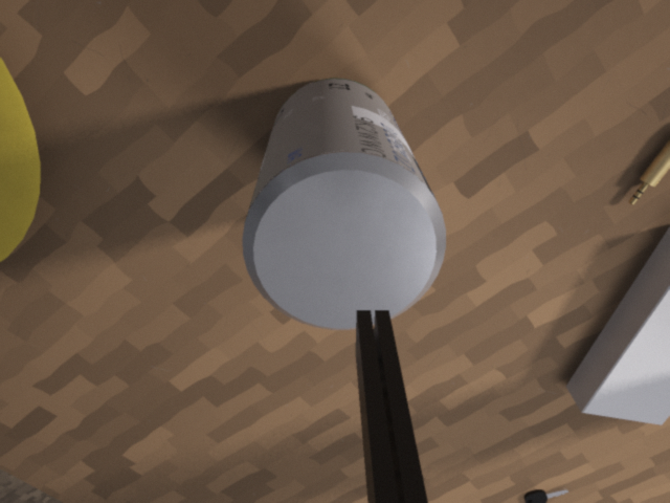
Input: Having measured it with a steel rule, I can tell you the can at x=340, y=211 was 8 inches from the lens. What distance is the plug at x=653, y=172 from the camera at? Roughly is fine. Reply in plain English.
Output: The camera is 15 inches from the plug at x=653, y=172.
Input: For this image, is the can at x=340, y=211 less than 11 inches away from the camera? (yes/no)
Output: yes
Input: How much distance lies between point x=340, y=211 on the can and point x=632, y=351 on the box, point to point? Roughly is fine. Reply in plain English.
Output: Straight line: 14 inches.
